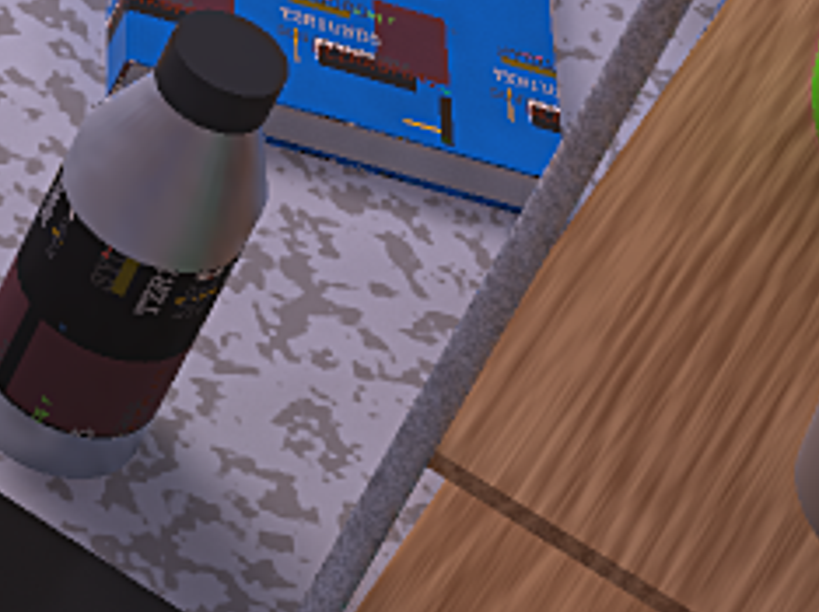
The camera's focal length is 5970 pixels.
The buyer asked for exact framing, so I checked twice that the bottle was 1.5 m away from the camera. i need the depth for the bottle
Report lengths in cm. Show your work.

Depth: about 150.0 cm (from the question)
No estimate is needed, so the answer is 150.0 cm.
